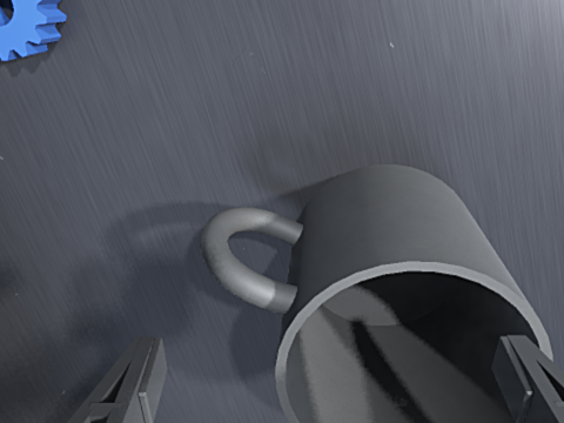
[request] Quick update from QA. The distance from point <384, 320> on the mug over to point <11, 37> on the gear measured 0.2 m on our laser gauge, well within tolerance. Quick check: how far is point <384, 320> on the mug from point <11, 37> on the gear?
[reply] 0.2 m.
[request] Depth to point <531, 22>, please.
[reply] 0.198 m.
